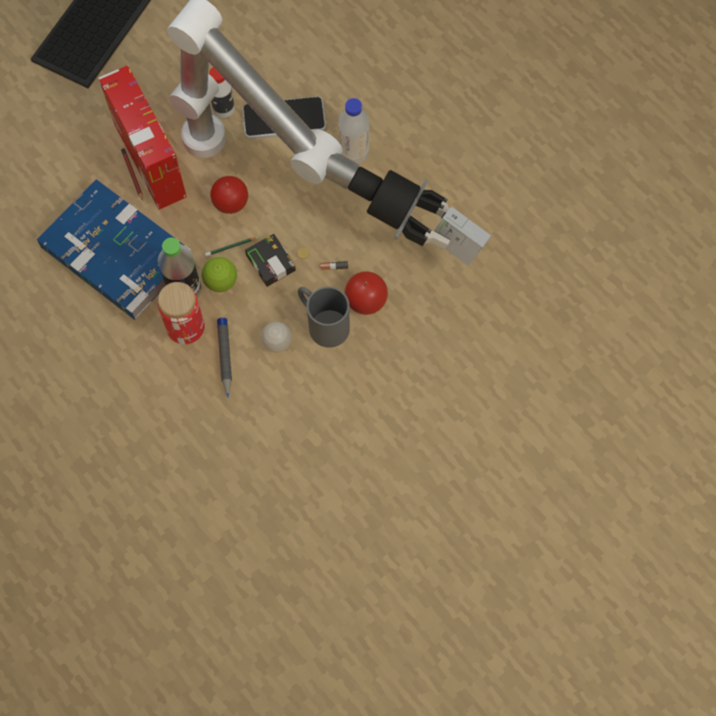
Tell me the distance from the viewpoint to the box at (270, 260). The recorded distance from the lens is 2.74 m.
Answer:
2.74 m.
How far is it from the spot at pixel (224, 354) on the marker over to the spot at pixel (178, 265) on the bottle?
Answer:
About 0.21 m.
